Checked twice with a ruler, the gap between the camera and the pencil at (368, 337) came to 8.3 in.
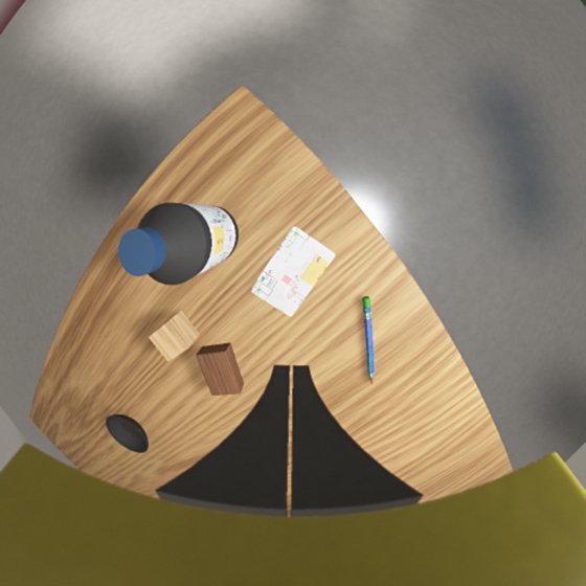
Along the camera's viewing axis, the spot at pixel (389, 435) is 9.9 in out.
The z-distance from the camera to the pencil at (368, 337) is 8.3 in.
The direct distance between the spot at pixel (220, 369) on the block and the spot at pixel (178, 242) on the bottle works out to 5.2 in.
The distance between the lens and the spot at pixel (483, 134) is 26 in.
